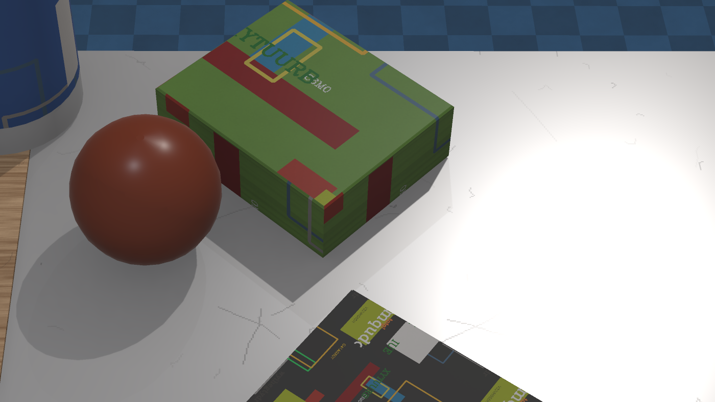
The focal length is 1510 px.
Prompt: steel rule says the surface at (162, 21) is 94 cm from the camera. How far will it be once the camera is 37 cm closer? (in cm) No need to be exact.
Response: That would be 57 cm.

